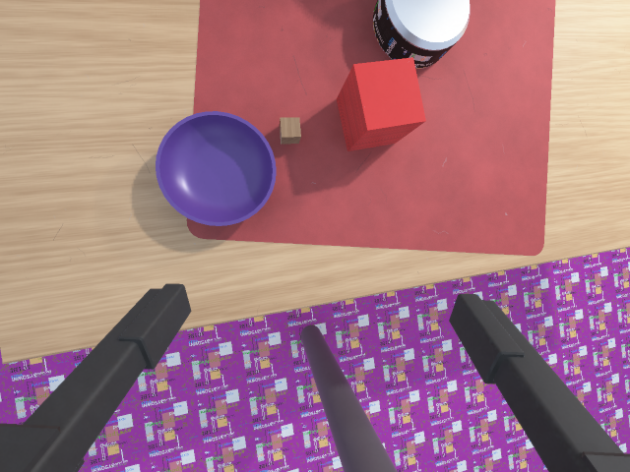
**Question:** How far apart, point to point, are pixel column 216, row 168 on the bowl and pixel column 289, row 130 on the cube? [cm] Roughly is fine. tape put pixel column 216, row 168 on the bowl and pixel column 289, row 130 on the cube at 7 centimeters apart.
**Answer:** Based on your figure, 7 centimeters.

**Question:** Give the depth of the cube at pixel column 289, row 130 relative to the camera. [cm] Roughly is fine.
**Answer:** It's 22 centimeters away.

